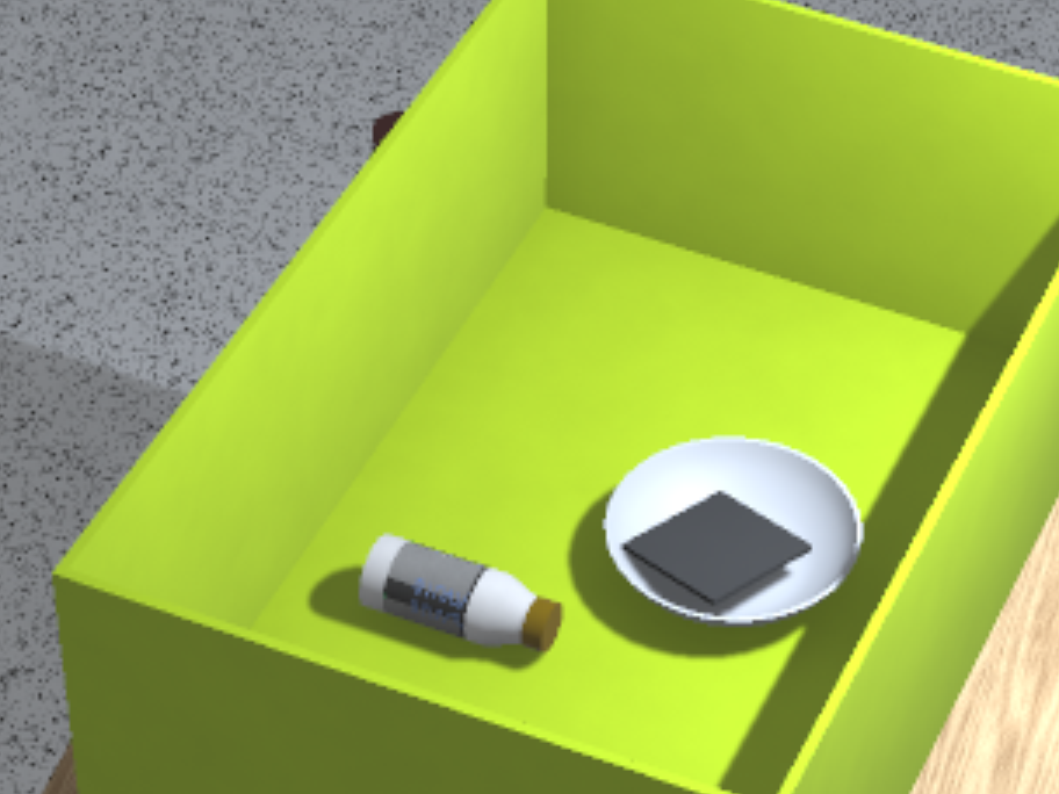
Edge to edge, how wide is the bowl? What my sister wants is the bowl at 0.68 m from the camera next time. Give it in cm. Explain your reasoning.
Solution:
Distance ≈ 227.7 cm
Opposite edges: (607, 532), (858, 532)
Apparent size = 858 − 607 = 251 px
Focal length ≈ 3850 px
Real size = distance × apparent size / focal length = 227.7 × 251 / 3850 = 14.8 cm
